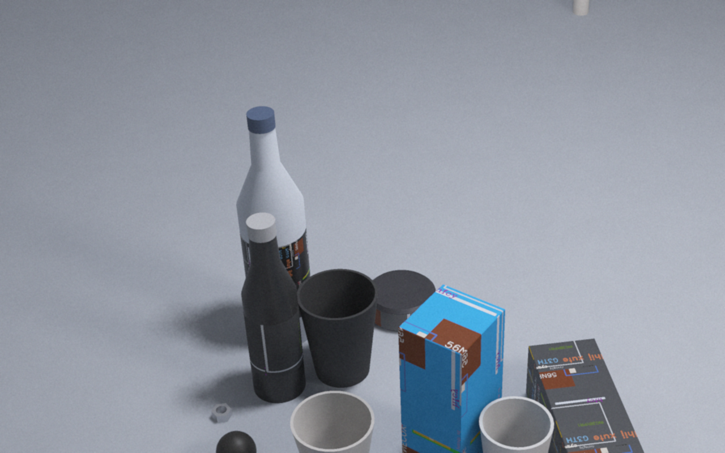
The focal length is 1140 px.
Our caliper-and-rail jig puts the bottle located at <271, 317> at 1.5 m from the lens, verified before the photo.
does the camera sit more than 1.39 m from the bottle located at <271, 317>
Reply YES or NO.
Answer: YES
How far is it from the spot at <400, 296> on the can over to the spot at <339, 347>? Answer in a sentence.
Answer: I get 0.18 m.
